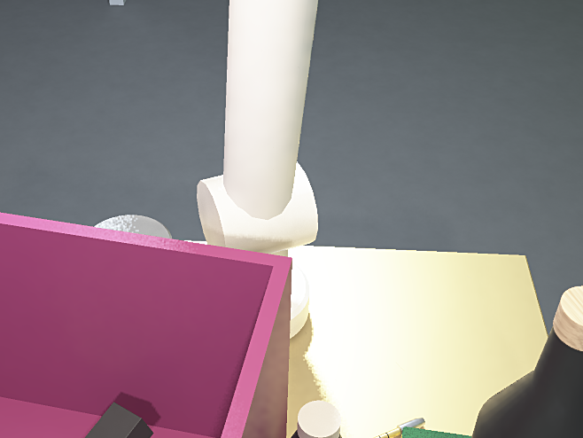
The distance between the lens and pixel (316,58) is 257 cm.
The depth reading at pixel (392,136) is 224 cm.
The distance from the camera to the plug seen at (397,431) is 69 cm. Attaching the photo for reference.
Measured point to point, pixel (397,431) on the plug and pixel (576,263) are 132 cm apart.
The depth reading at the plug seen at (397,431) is 69 cm.
